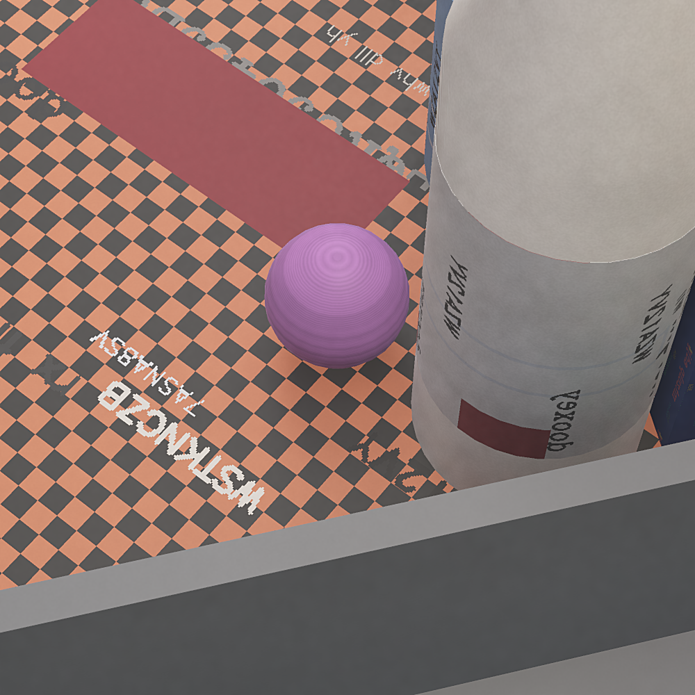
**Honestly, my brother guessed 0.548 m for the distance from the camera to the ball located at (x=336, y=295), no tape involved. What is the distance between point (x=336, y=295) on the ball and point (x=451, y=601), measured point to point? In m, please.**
0.121 m

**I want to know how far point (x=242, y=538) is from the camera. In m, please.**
0.456 m

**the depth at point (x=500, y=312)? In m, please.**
0.492 m

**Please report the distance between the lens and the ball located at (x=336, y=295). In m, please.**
0.579 m

